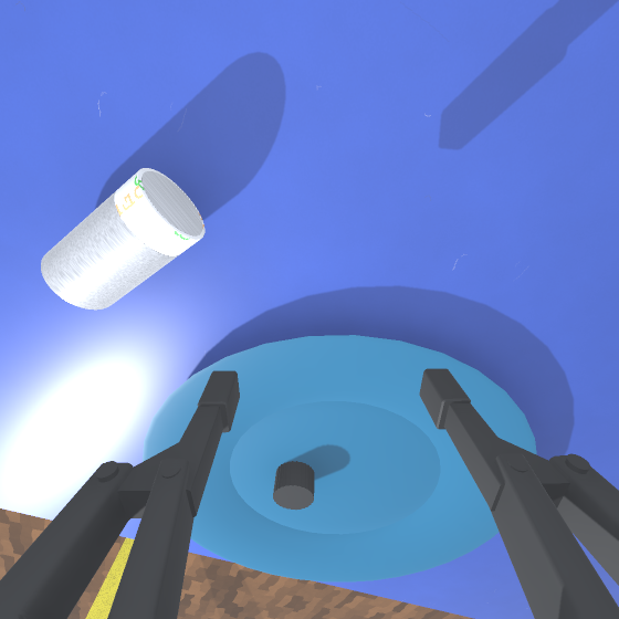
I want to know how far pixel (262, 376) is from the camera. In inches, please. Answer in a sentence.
Pixel (262, 376) is at a depth of 6.7 in.
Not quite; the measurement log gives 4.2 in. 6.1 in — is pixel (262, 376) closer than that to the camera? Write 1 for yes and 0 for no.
1
